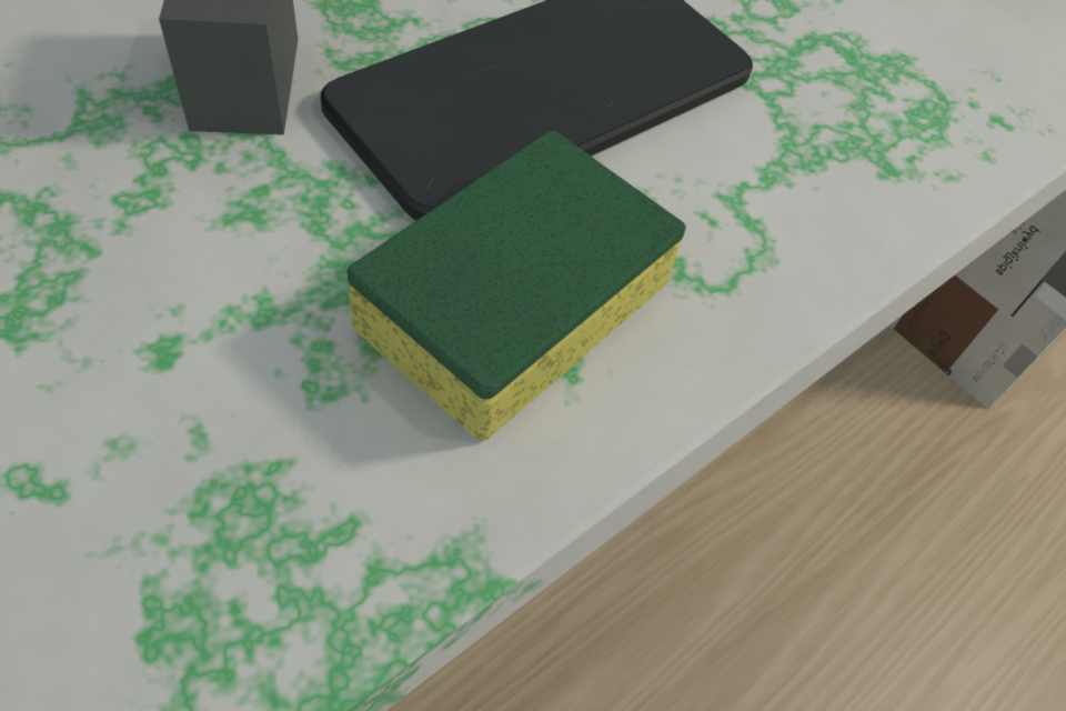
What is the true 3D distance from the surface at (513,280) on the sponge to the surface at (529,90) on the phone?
About 111 mm.
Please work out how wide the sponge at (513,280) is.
About 62 mm.
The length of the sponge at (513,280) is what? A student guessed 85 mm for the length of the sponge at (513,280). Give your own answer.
About 92 mm.
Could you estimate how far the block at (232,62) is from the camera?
About 310 mm.
